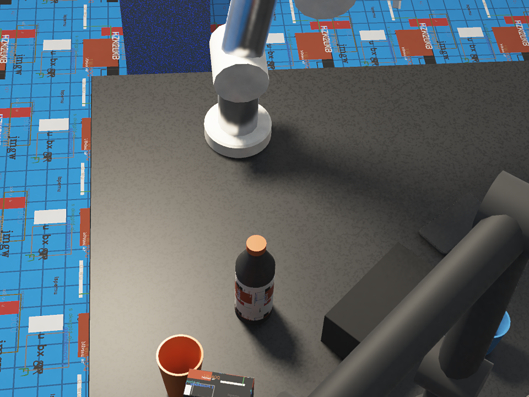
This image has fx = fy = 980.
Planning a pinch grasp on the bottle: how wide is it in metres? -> 0.06 m.
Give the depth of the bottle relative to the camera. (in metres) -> 1.5 m.
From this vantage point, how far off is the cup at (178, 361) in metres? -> 1.5 m.
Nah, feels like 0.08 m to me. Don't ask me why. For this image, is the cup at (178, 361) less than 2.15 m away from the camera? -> Yes.
